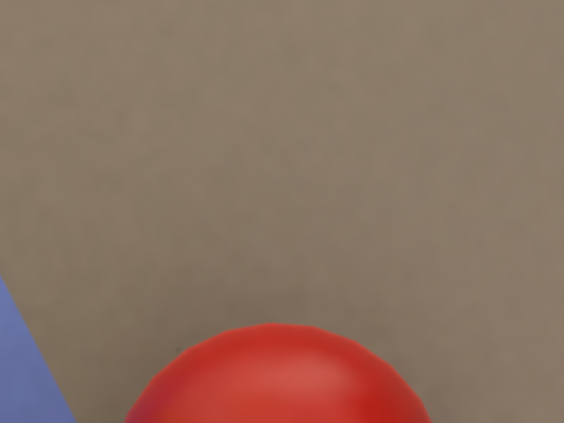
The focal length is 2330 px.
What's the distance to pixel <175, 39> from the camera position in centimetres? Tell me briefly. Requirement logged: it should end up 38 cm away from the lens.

The z-distance from the camera to pixel <175, 39> is 47.3 centimetres.

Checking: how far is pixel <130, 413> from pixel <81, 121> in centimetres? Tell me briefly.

The straight-line distance between pixel <130, 413> and pixel <81, 121> is 7.4 centimetres.

